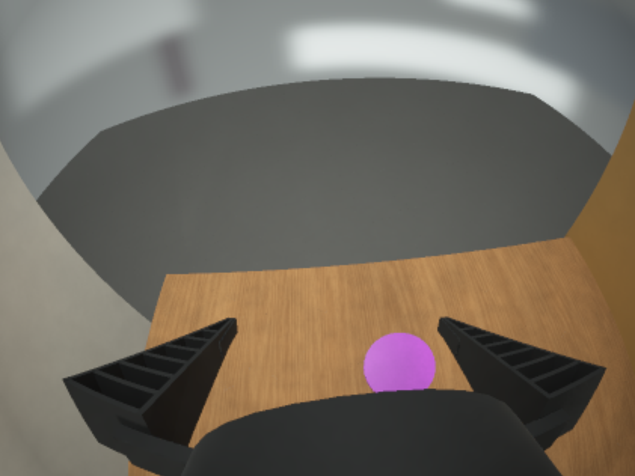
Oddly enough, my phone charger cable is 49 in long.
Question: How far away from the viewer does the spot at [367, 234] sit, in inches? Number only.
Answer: 61

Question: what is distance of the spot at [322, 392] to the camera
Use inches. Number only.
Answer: 12.5

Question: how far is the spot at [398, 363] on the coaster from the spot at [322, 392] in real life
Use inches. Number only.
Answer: 4.4

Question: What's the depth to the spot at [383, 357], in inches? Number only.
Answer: 13.3

